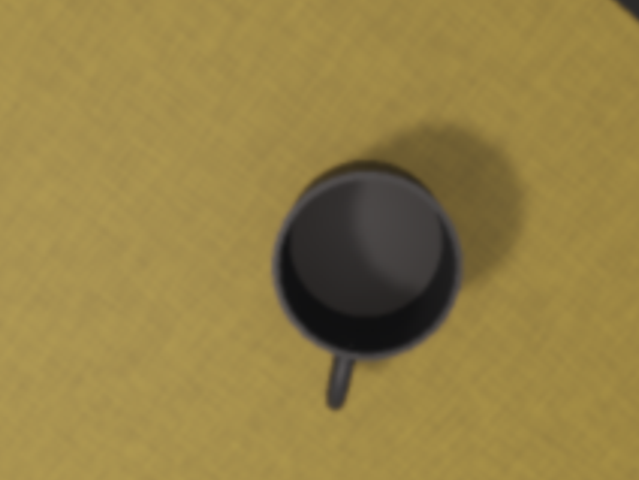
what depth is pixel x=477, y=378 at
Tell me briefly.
The depth is 477 mm.
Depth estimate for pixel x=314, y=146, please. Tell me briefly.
I'd estimate 461 mm.
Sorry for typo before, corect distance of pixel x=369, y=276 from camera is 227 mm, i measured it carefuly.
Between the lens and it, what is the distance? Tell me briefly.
It's 227 mm.
